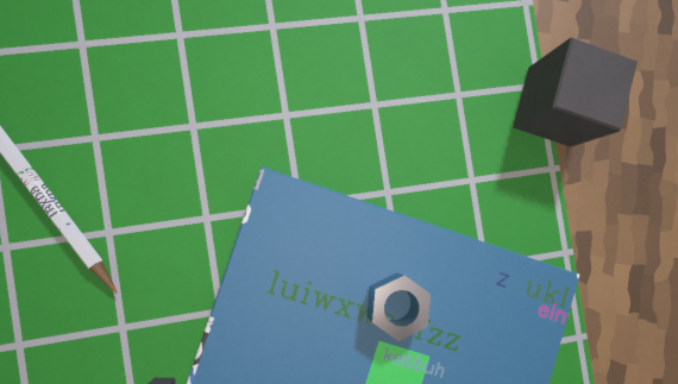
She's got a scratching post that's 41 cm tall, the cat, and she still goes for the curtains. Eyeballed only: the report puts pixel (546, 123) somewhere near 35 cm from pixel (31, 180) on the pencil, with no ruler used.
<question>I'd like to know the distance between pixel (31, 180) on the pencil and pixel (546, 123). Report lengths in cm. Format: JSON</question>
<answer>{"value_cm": 25.7}</answer>
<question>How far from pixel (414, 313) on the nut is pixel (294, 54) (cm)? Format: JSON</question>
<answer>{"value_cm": 14.7}</answer>
